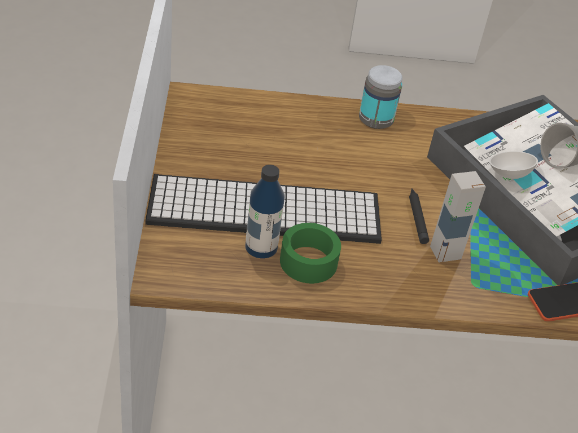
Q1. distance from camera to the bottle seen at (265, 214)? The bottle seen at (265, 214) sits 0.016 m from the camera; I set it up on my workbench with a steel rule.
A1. That 0.016 m doesn't fit this picture. I'd estimate 1.55 m.

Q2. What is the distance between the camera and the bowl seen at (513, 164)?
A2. ~1.81 m

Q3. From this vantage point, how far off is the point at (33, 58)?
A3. ~3.41 m

